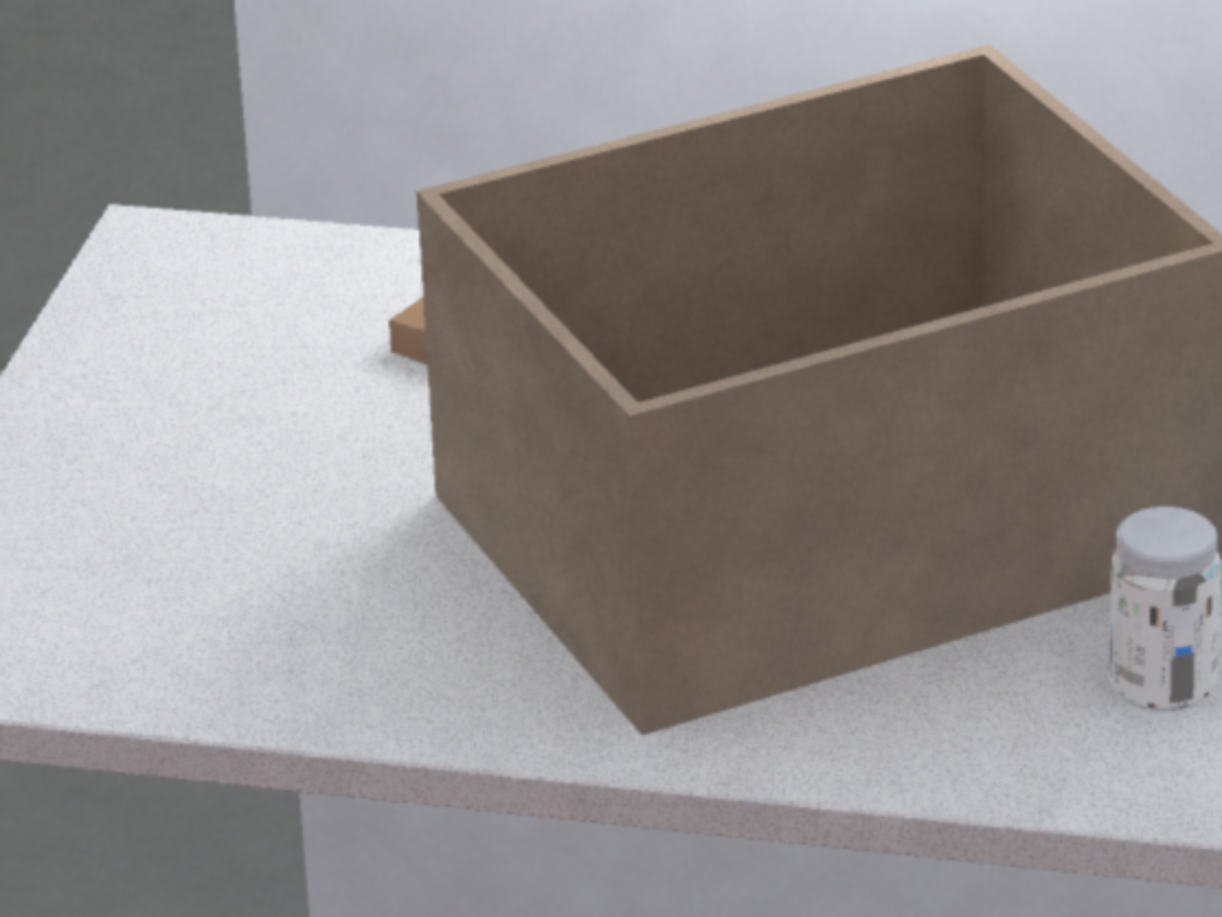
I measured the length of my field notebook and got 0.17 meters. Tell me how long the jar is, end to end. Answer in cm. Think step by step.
Depth ≈ 292.7 cm
Edges: (1164, 507), (1164, 709)
Size in pixels = 709 − 507 = 202 px
Focal length ≈ 5000 px
Actual size = depth × size in pixels ÷ focal length = 292.7 × 202 ÷ 5000 = 11.8 cm
